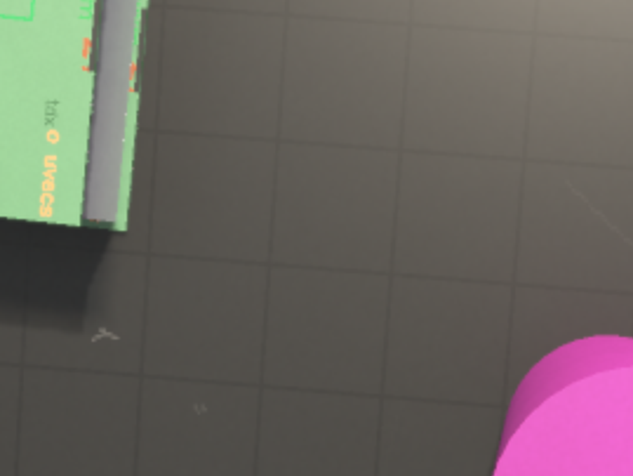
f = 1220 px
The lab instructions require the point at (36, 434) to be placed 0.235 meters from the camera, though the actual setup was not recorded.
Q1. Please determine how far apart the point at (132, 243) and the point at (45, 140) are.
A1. 0.031 meters.

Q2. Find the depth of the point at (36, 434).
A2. 0.251 meters.

